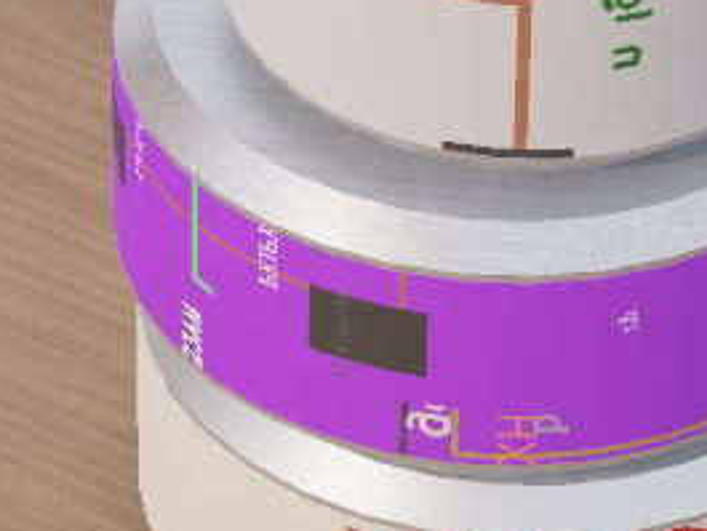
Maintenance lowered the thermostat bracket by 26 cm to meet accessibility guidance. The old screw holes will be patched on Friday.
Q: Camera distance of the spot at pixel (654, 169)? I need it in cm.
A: 84.7
